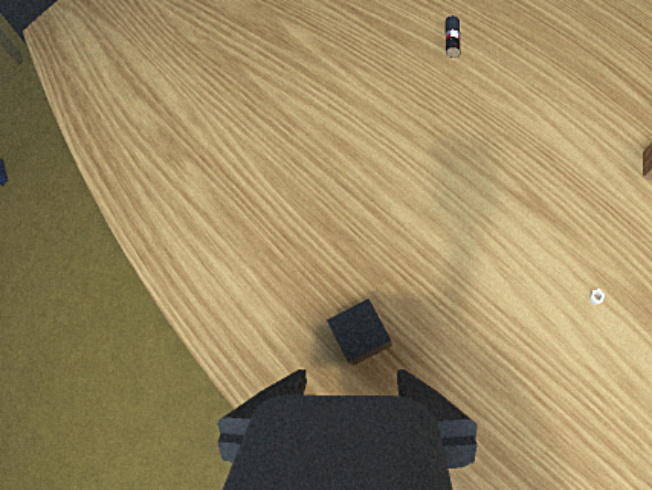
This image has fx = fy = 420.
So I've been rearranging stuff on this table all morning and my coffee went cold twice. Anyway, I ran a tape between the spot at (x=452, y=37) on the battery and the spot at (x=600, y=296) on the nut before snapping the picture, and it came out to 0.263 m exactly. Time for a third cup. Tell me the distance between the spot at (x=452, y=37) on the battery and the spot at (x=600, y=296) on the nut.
0.263 m.
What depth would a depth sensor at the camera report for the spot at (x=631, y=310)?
0.242 m.
